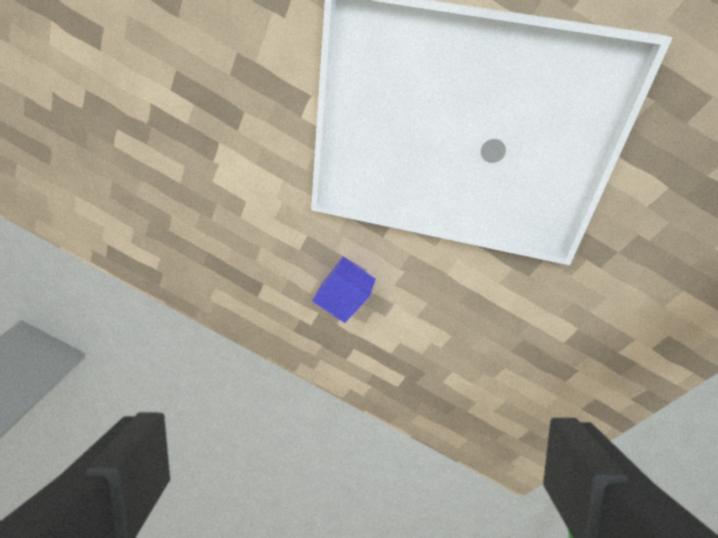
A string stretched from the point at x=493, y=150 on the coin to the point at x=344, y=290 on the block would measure 18 centimetres.
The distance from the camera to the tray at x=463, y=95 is 35 centimetres.
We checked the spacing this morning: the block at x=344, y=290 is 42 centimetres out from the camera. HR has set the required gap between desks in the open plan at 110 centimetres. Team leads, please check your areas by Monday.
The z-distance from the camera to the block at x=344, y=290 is 42 centimetres.
